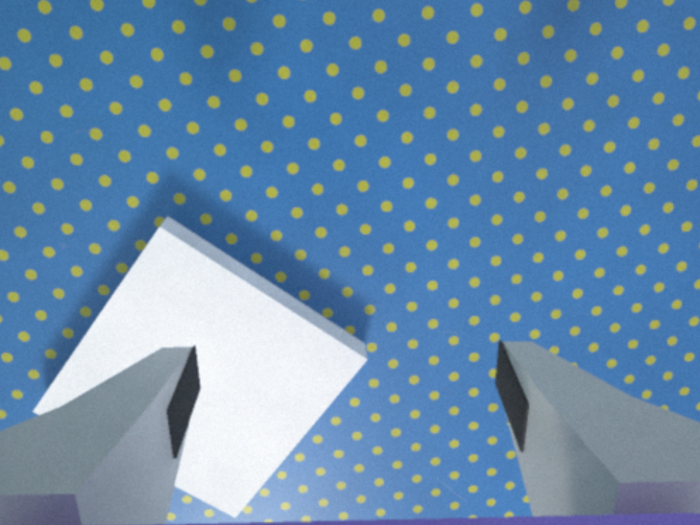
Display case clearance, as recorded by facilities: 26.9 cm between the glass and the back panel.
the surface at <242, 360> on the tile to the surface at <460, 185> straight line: 7.4 cm
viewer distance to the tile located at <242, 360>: 17.4 cm
